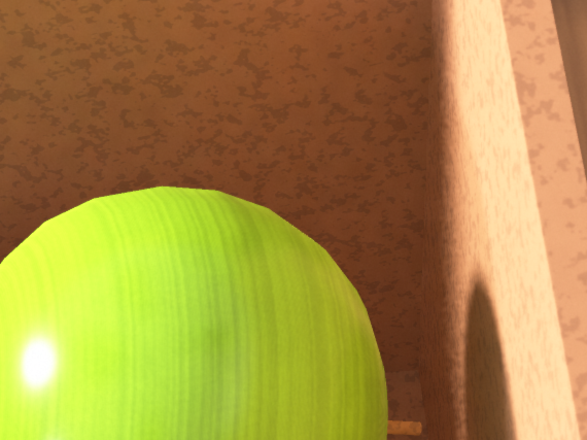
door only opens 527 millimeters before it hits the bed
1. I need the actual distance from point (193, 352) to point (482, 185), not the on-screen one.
Just about 65 millimeters.
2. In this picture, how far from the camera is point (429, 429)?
I'd say 627 millimeters.
